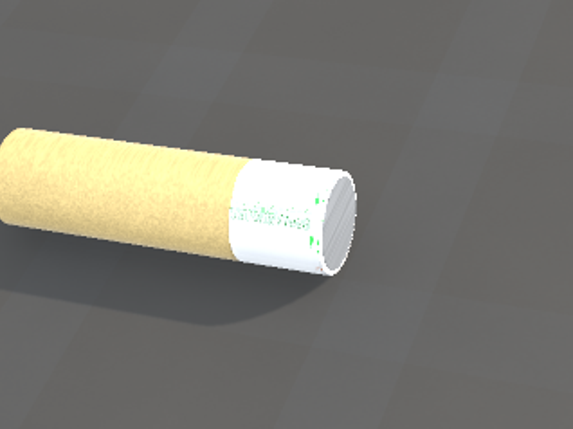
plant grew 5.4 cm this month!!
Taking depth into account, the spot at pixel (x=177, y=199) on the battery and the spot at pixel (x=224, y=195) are 0.9 cm apart.
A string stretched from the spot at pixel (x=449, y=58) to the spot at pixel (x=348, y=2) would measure 3 cm.
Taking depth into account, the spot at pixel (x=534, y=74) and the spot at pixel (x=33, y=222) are 10.1 cm apart.
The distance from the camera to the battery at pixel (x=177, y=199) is 29.2 cm.
